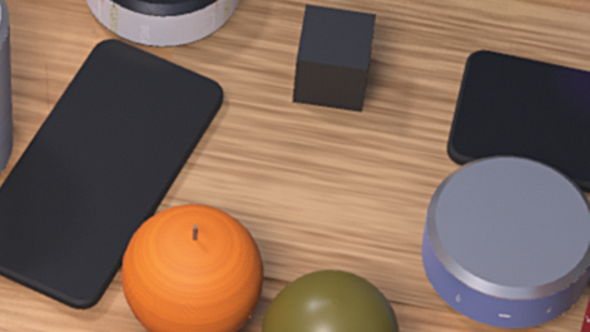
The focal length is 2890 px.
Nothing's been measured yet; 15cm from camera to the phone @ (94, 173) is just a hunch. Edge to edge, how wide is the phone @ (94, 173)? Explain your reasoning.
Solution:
Distance from the camera ≈ 146.5 cm
Endpoints: (35, 134), (156, 210)
Span in pixels = sqrt((156 - 35)^2 + (210 - 134)^2) = 143 px
Real span = distance from the camera * span in pixels / focal length = 146.5 * 143 / 2890 = 7.2 cm
